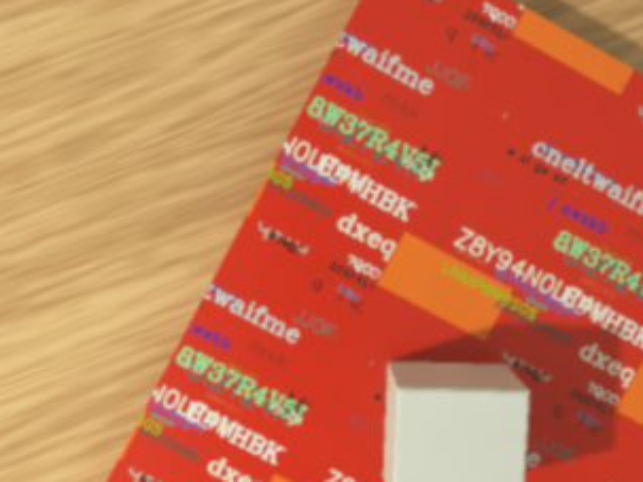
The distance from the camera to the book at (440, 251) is 30 cm.
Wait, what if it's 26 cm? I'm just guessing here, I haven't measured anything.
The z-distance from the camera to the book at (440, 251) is 30 cm.
